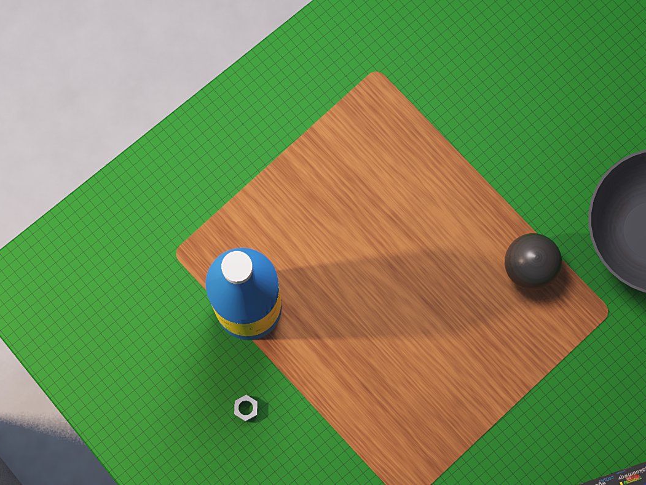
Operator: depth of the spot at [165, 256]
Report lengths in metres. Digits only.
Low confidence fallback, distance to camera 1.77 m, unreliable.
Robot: 1.95
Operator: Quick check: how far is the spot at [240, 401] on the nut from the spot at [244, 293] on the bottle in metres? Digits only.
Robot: 0.24
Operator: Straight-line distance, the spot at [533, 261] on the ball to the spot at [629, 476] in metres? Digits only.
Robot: 0.26
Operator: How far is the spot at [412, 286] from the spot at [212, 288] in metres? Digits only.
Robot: 0.3
